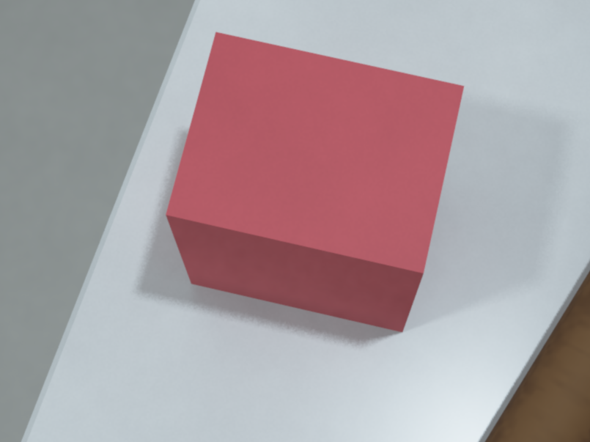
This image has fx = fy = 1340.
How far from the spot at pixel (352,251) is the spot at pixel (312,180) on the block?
~20 millimetres
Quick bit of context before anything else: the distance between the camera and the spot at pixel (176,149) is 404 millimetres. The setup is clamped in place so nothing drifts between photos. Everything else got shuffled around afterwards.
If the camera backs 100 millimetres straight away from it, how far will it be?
504 millimetres
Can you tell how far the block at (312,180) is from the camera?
~324 millimetres
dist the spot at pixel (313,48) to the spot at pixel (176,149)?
~52 millimetres
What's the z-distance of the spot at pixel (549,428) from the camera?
~355 millimetres
